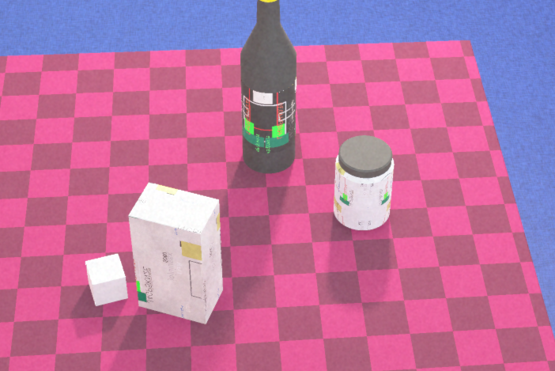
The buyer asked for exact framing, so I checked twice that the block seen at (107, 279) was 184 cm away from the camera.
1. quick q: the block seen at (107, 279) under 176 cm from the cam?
No
